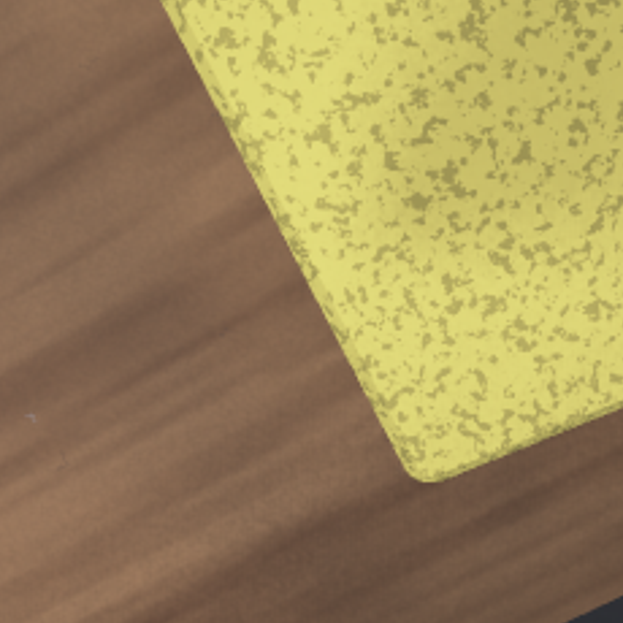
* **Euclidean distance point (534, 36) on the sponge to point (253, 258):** 6 cm
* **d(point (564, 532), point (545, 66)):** 8.5 cm
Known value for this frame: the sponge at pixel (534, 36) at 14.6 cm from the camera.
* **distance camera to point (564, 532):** 20.1 cm
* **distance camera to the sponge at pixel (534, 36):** 14.6 cm
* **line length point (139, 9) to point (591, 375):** 7.1 cm
